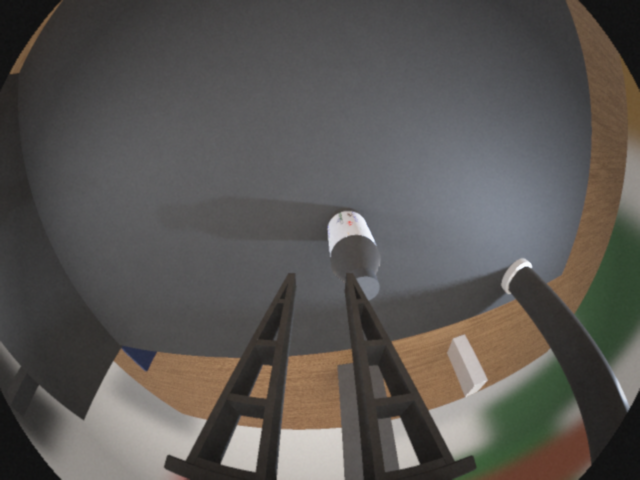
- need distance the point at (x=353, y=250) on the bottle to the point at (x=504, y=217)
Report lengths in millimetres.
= 324
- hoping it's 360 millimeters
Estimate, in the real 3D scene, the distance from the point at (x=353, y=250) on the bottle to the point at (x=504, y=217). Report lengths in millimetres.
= 324
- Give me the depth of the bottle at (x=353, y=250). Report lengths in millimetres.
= 205
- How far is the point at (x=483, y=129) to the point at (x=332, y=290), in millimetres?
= 359
